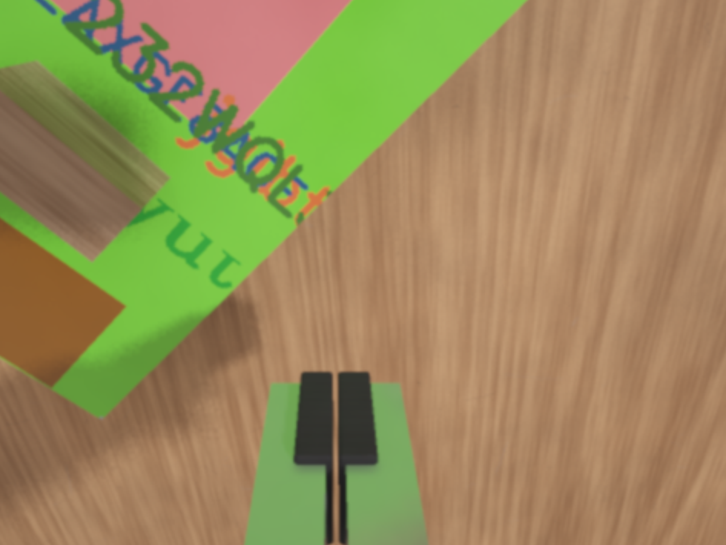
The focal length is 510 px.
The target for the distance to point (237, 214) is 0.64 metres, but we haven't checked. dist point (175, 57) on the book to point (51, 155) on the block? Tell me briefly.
Point (175, 57) on the book and point (51, 155) on the block are 0.034 metres apart.
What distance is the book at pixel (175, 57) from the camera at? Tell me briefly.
Measured from the camera, the book at pixel (175, 57) is 0.108 metres away.
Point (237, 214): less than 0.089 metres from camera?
No
